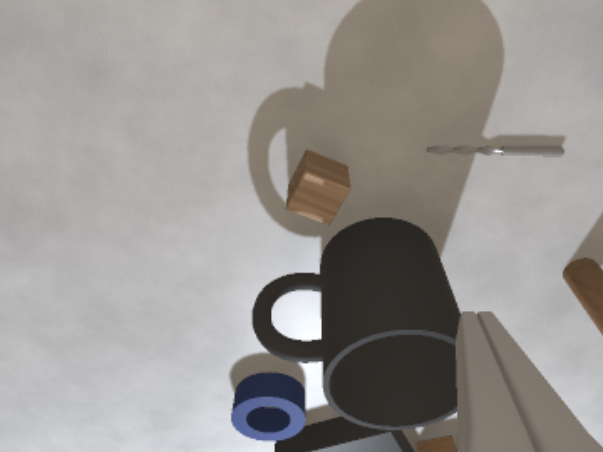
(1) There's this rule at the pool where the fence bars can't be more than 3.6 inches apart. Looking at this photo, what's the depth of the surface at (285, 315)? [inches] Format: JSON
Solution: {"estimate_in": 12.3}
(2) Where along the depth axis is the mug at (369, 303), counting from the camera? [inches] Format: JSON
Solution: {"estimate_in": 8.4}
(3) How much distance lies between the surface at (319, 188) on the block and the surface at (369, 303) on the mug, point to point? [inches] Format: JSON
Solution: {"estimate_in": 2.3}
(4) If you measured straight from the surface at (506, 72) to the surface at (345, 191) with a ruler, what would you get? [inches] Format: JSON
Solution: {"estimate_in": 3.9}
